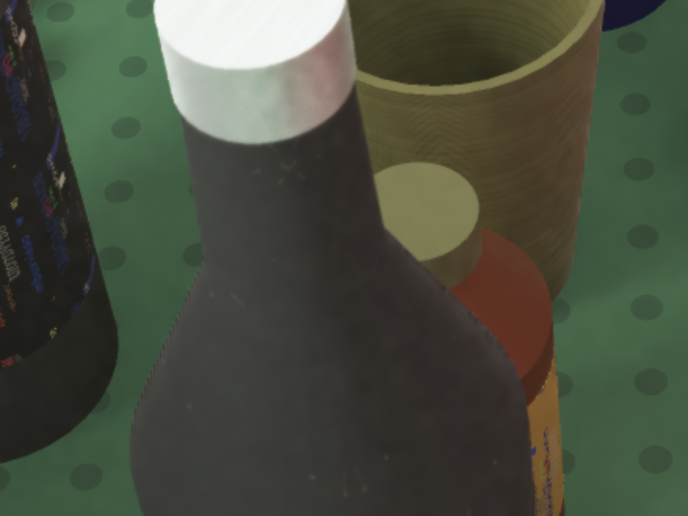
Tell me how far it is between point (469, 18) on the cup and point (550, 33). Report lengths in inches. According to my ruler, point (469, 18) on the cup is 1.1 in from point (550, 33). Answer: 1.1
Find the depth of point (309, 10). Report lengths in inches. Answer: 17.1
